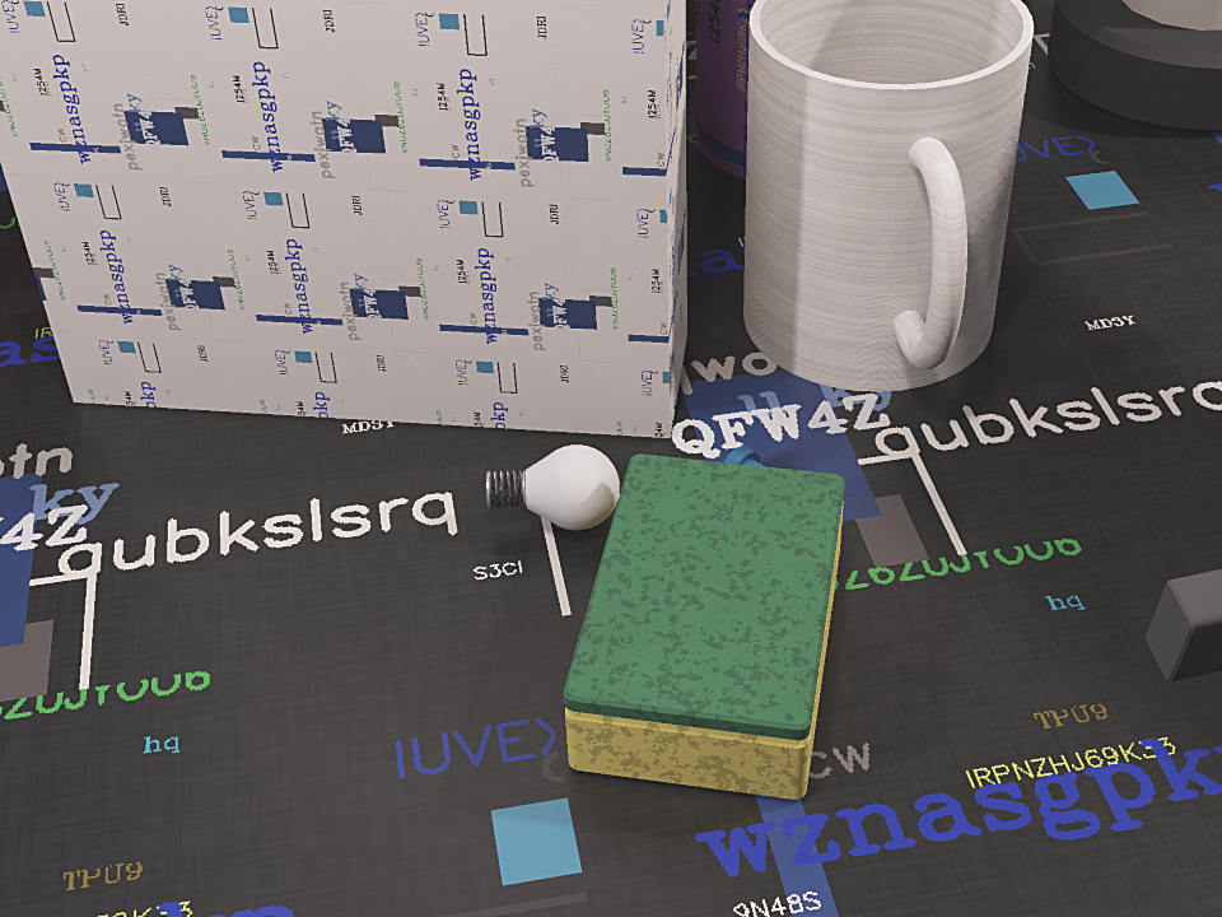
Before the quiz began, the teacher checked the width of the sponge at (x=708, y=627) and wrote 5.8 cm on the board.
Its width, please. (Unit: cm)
5.8 cm.
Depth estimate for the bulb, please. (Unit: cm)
Approximately 46.5 cm.
